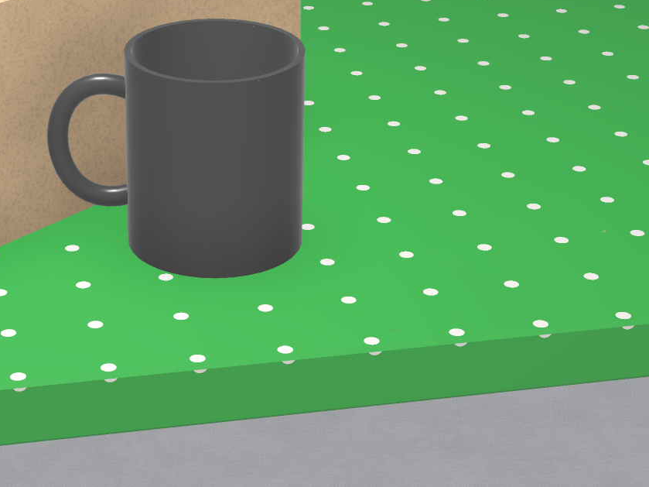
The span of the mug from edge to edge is 11.9 cm.
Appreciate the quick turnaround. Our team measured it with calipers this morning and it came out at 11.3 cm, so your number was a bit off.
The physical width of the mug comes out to 11.3 cm.
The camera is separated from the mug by 84 cm.
